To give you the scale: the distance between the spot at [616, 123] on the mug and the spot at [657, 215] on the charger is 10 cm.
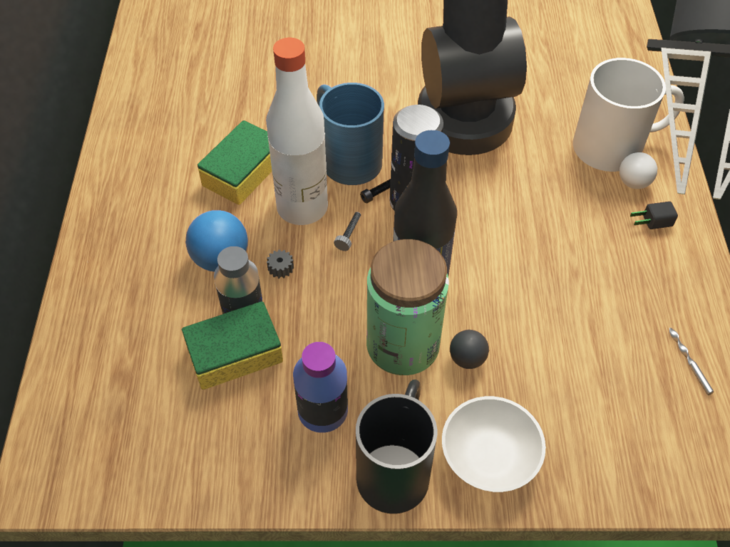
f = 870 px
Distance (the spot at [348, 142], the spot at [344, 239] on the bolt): 9.7 cm.
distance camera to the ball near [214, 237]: 79.2 cm.
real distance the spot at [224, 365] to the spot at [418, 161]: 24.3 cm.
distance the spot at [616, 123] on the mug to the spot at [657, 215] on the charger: 10 cm.
